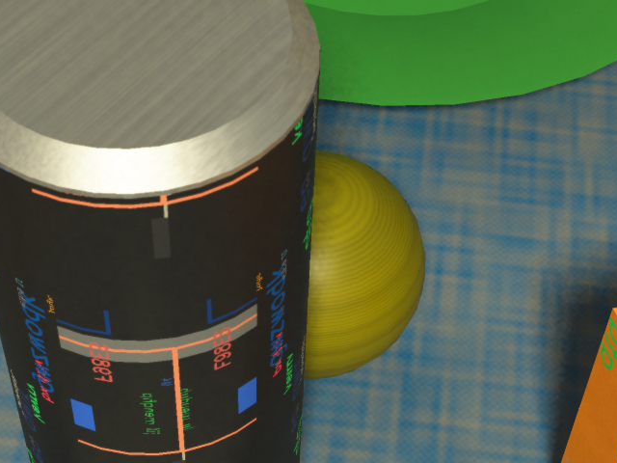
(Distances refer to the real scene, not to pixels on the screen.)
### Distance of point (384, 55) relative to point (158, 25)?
17.9 cm

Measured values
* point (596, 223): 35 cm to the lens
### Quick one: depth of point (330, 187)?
29 cm

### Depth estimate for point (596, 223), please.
35 cm

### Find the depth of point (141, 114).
18.6 cm

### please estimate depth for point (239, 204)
19.2 cm

